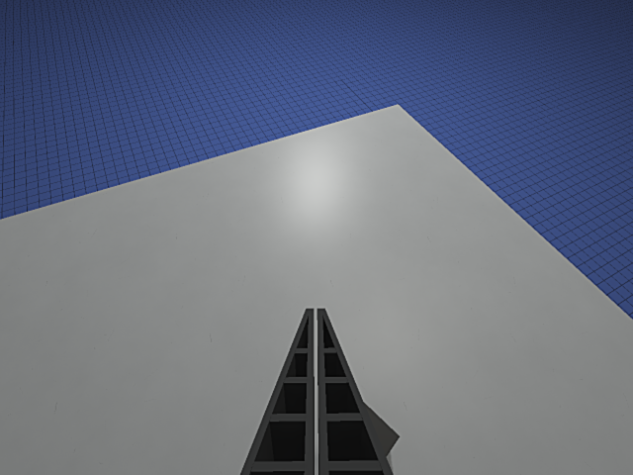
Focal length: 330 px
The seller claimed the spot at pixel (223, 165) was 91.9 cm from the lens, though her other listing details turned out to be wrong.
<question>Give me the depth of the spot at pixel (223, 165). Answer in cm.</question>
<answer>roughly 55.3 cm</answer>
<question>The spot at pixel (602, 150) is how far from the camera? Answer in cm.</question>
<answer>roughly 170.3 cm</answer>
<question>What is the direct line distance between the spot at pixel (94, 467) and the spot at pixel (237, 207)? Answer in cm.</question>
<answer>roughly 33.5 cm</answer>
